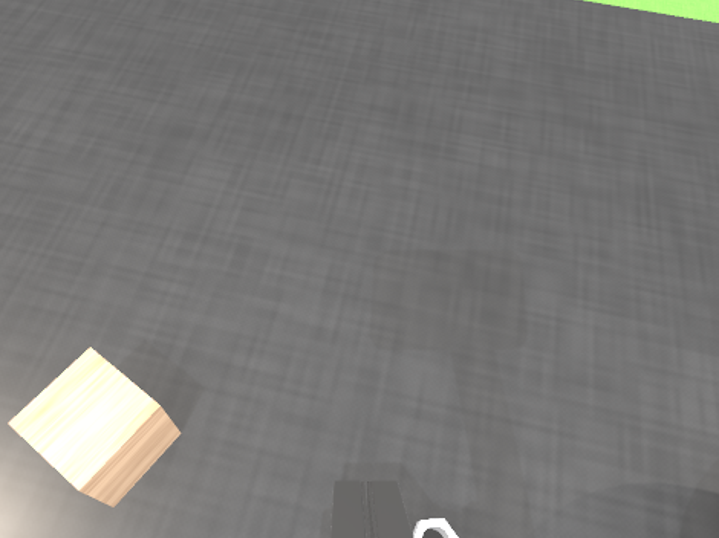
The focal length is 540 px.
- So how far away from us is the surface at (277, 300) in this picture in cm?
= 21
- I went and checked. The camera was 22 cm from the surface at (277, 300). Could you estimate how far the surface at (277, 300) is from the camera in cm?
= 22
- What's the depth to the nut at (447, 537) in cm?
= 17.3
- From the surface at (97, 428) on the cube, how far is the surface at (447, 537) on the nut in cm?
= 11.5
